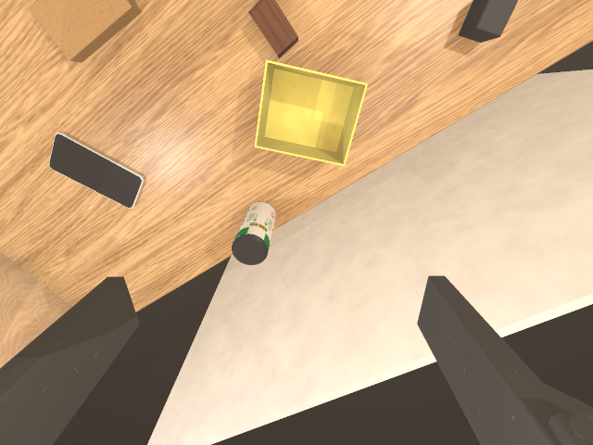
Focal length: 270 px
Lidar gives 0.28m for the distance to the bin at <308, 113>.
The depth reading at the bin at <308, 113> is 0.28m.
